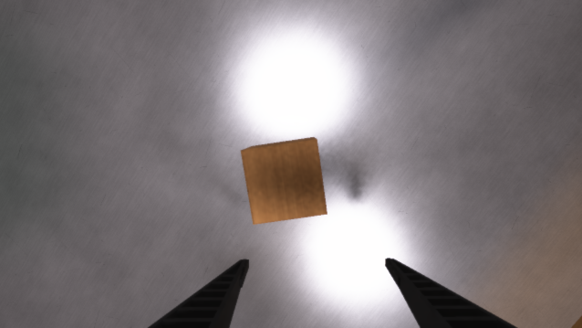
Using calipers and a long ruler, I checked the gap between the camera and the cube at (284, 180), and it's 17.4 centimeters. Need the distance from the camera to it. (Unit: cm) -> It's 17.4 centimeters.
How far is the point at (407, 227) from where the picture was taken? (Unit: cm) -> That's 22.1 centimeters.
